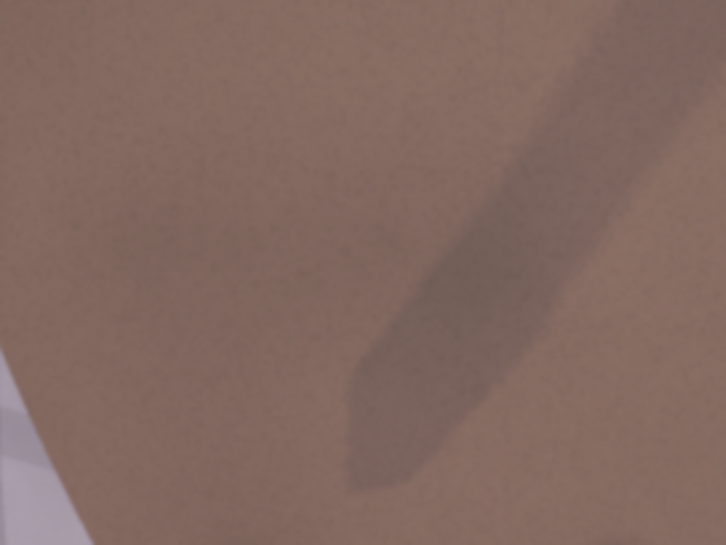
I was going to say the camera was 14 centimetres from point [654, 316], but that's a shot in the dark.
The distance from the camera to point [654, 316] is 12.2 centimetres.
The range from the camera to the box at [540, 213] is 12.1 centimetres.
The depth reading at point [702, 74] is 11.3 centimetres.
